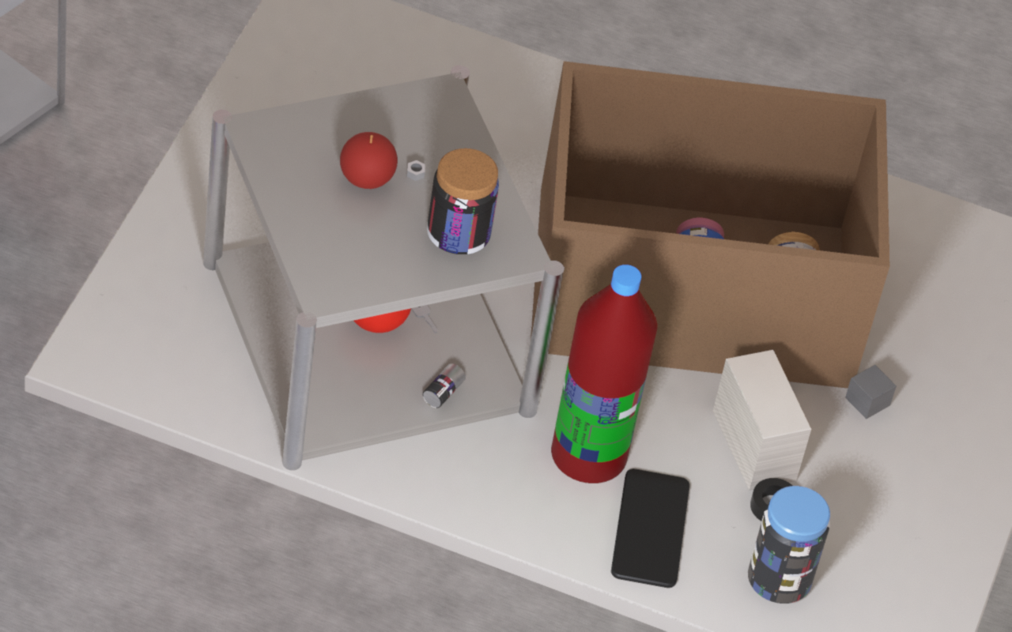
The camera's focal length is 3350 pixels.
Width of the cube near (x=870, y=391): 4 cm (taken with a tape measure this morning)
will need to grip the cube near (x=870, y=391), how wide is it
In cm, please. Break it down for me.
Physical size = 4.0 cm (given)
No estimate is needed, so the answer is 4.0 cm.
